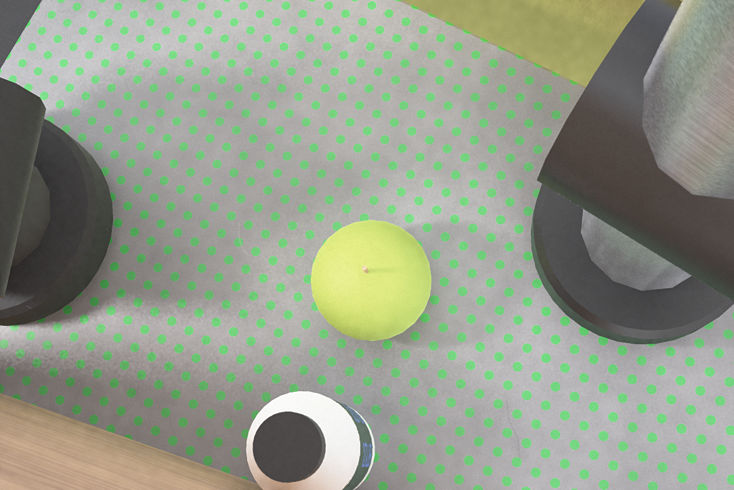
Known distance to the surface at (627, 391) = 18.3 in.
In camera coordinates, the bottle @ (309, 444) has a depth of 14.5 in.
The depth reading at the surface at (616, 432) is 18.2 in.
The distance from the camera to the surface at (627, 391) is 18.3 in.
